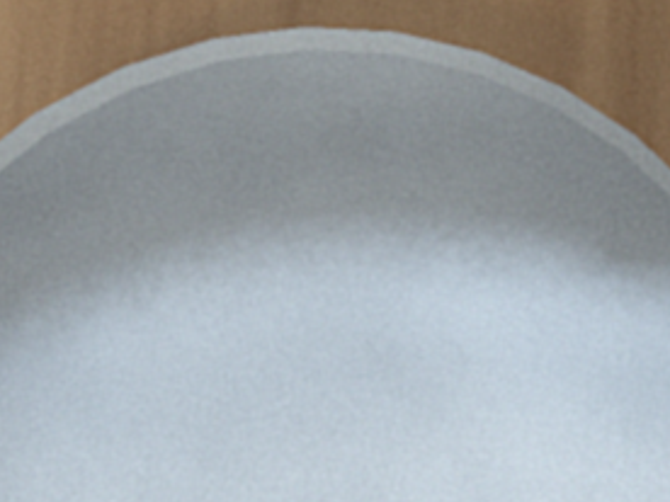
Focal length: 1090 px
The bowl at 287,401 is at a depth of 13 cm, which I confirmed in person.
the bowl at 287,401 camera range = 13 cm.
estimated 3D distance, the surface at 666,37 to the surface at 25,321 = 9.1 cm.
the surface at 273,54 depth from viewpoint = 10.9 cm.
